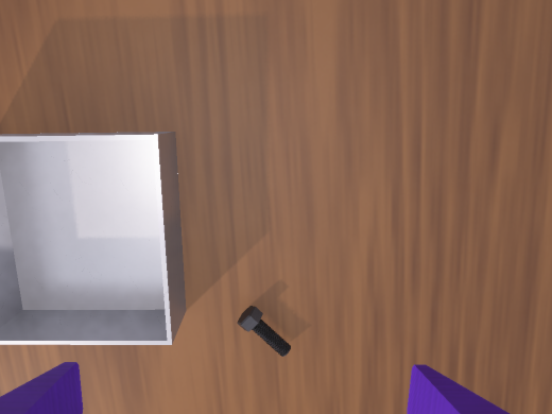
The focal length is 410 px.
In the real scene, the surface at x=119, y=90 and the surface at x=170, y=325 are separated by 4.6 in, point to point.
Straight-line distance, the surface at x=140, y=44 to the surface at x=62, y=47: 1.5 in.
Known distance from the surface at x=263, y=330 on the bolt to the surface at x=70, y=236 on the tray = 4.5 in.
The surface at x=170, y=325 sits 7.4 in from the camera.
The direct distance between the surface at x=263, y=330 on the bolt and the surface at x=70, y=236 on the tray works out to 4.5 in.
